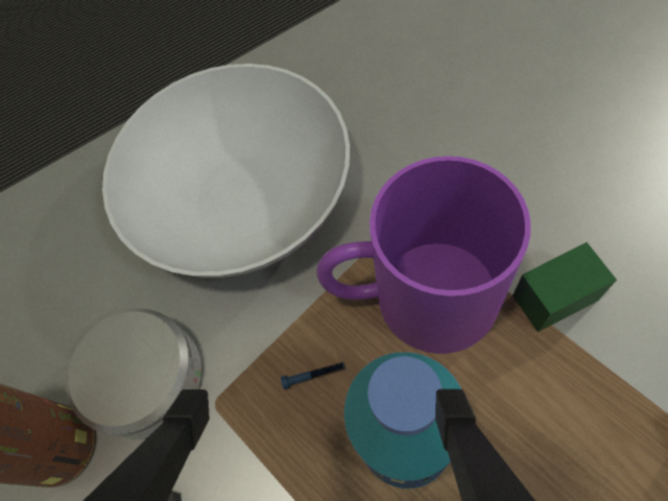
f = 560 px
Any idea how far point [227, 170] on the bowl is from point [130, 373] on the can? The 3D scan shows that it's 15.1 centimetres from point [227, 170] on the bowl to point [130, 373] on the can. 15.1 centimetres
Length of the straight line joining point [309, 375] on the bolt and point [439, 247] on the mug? About 11 centimetres
